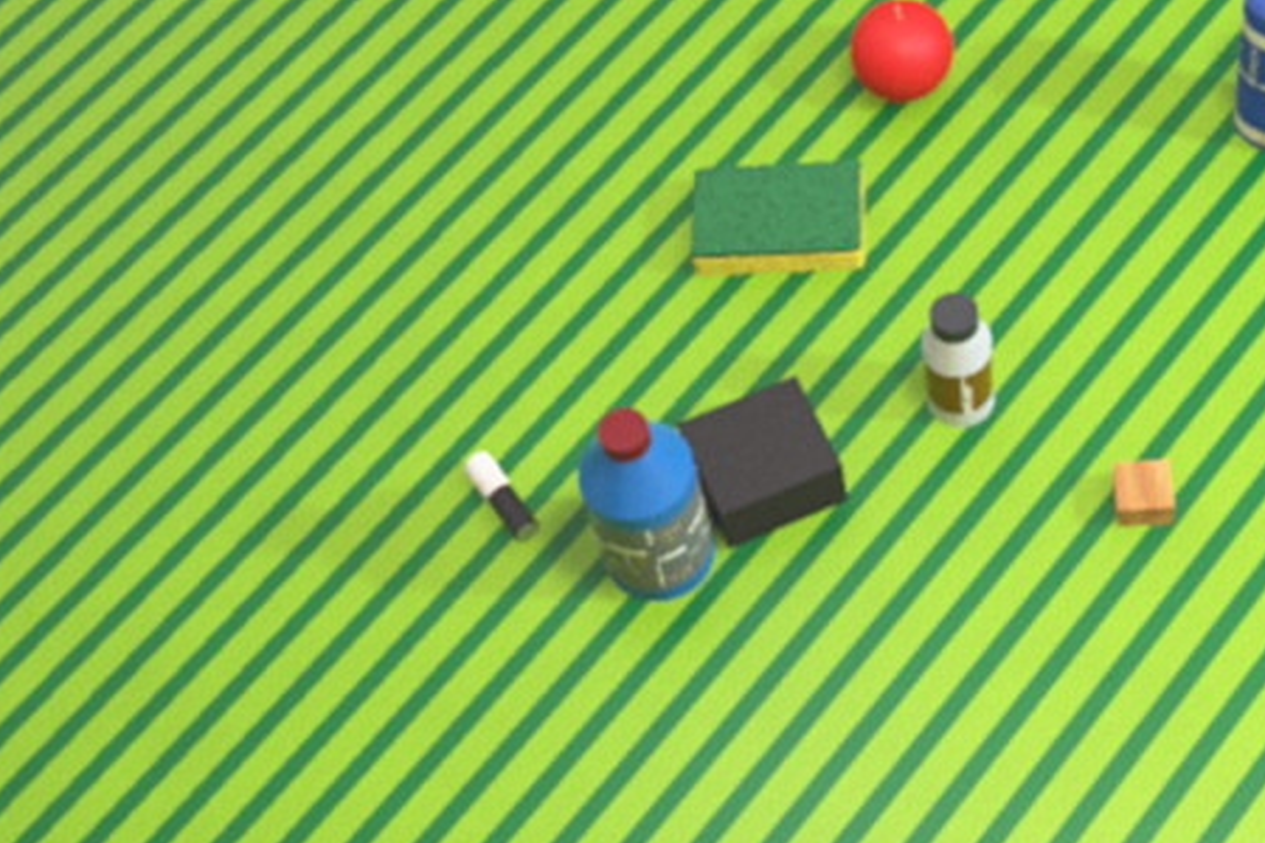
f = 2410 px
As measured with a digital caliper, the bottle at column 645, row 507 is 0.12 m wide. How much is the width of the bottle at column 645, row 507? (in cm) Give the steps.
Real size = 12.0 cm (from the question)
There's nothing to calculate: the width is 12.0 cm.
